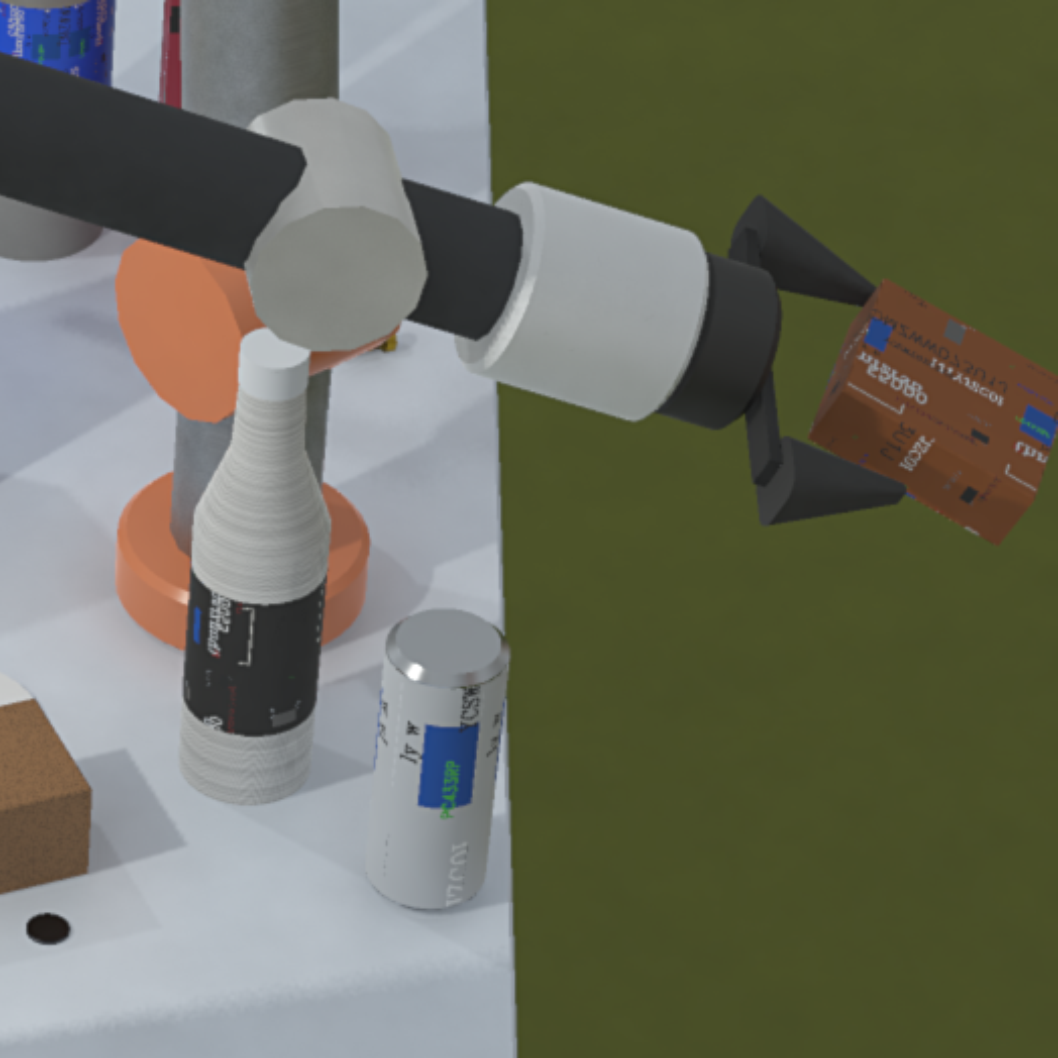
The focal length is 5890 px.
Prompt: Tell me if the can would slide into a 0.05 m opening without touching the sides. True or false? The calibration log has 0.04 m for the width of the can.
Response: true

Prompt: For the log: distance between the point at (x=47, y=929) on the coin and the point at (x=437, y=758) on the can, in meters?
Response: Straight line: 0.14 m.

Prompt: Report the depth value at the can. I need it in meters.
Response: That's 1.92 m.

